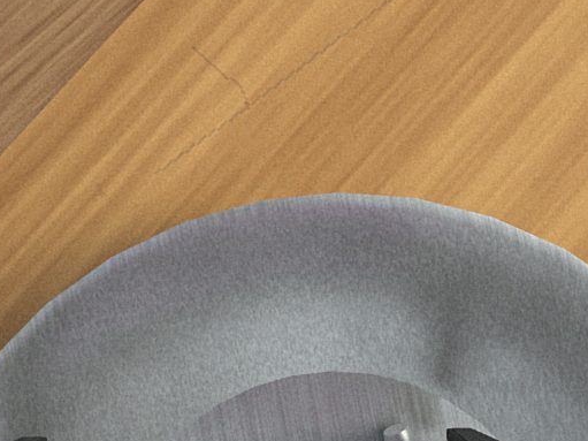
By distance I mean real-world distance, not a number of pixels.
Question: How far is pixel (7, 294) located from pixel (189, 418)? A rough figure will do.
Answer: 6 centimetres.

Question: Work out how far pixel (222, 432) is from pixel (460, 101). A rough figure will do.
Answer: 11 centimetres.

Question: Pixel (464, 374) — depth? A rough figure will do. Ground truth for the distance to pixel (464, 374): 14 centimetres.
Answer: 14 centimetres.

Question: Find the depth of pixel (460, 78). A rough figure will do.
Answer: 15 centimetres.

